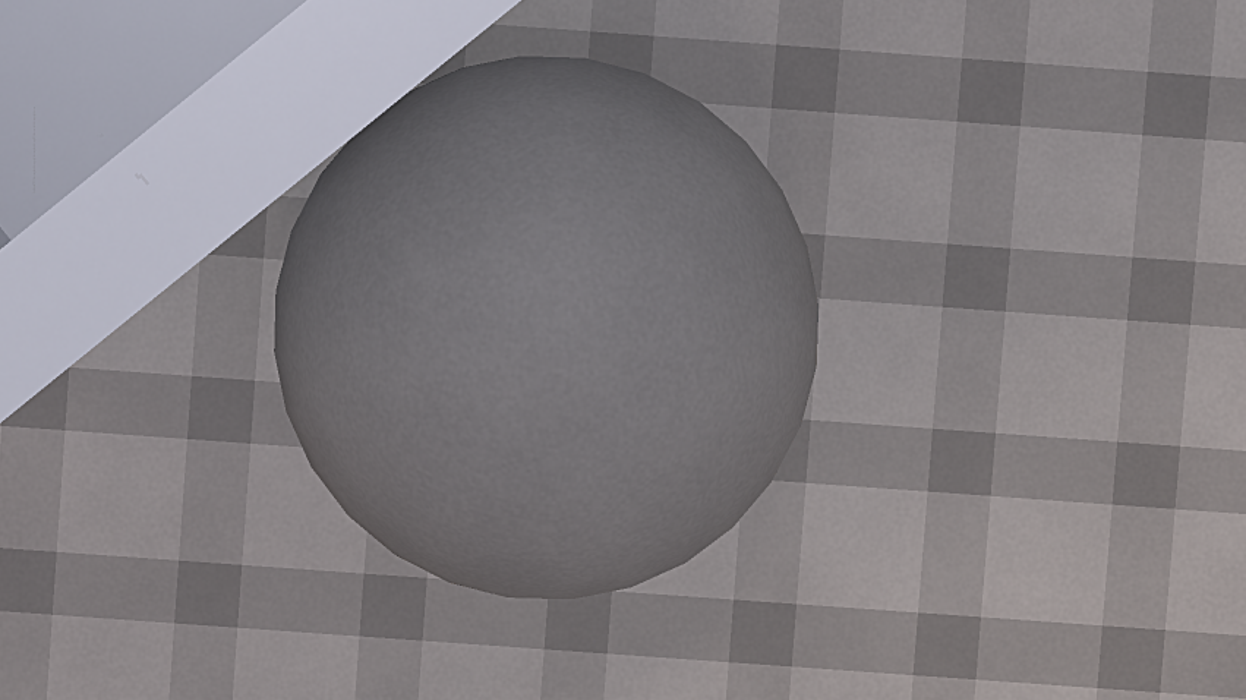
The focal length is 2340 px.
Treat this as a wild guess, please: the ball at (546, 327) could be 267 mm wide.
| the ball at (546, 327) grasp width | 63 mm |
